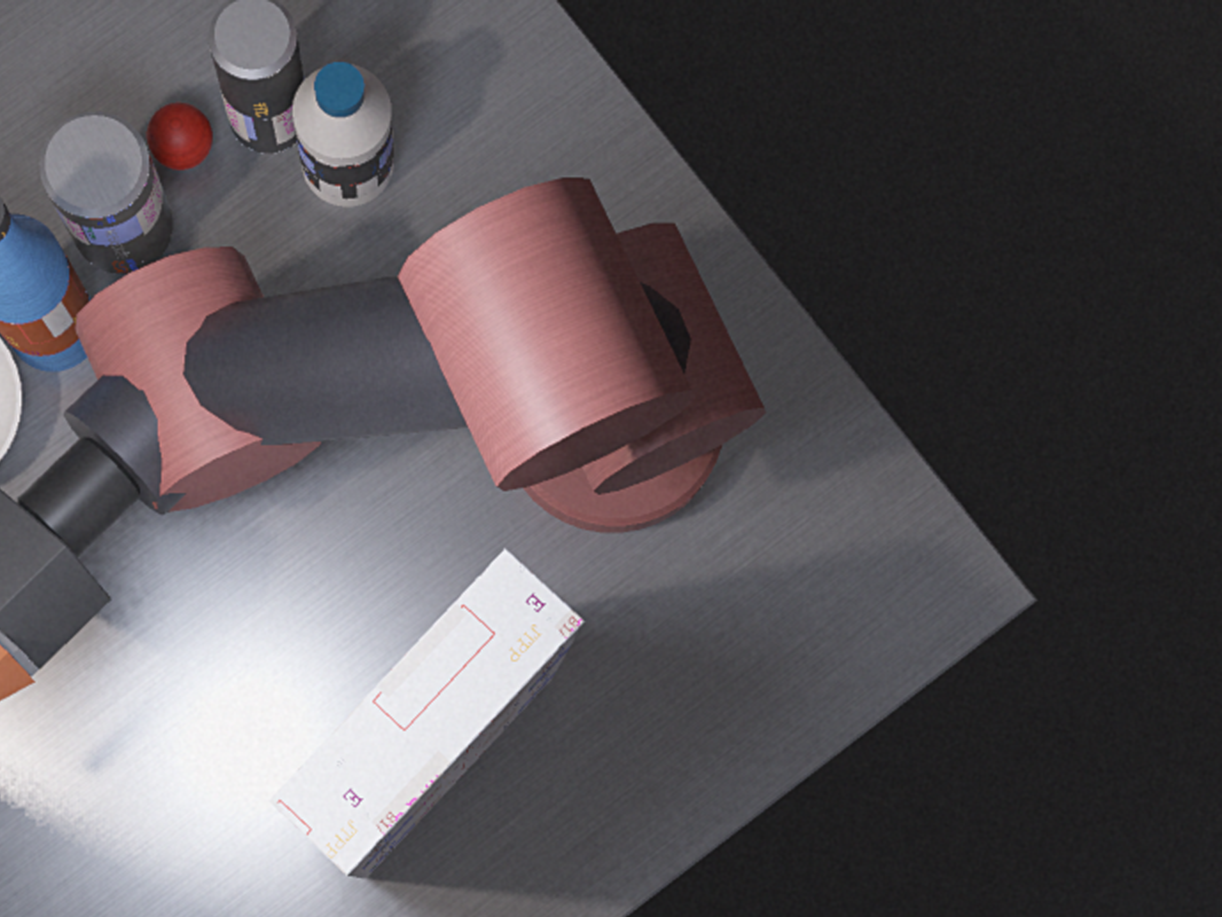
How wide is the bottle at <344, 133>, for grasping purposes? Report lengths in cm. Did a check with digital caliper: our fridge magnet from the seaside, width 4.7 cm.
5.9cm.
